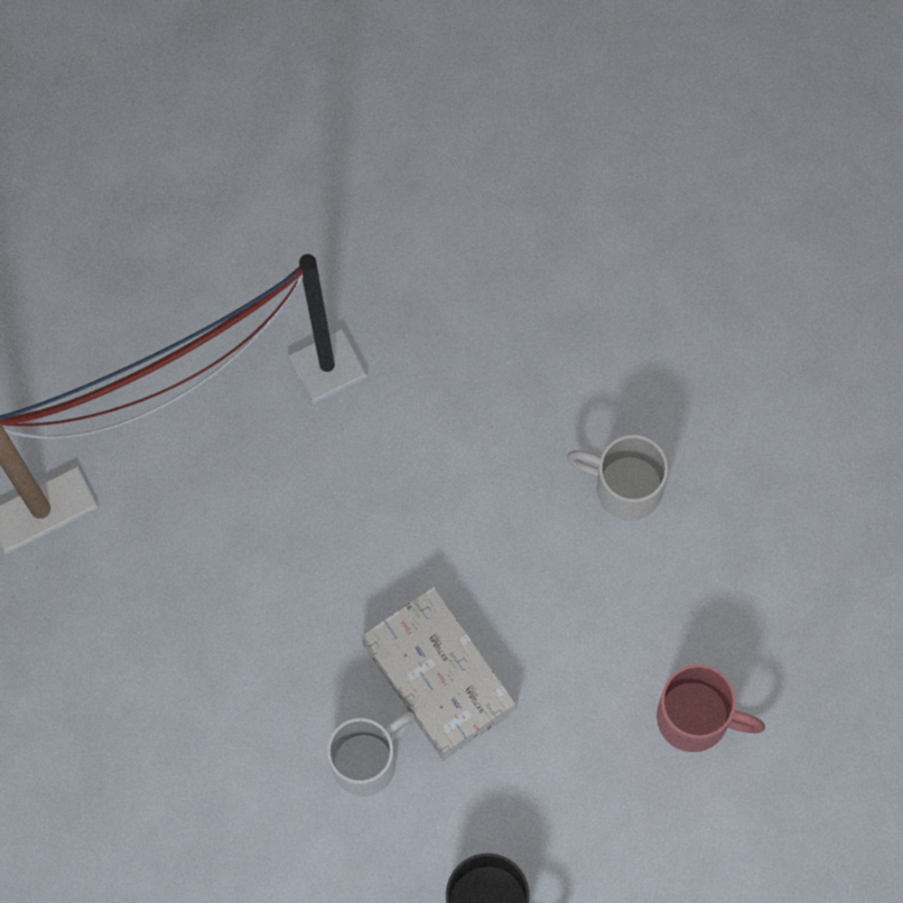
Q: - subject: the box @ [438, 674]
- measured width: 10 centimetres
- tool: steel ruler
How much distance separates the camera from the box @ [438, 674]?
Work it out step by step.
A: Actual size ≈ 10.0 cm (as stated)
Edge pixels: (401, 699), (476, 647)
Apparent size = √((476 − 401)² + (699 − 647)²) = 91 px
Focal length ≈ 3430 px
Distance = focal length × actual size / apparent size = 3430 × 10.0 / 91 = 376.9 cm
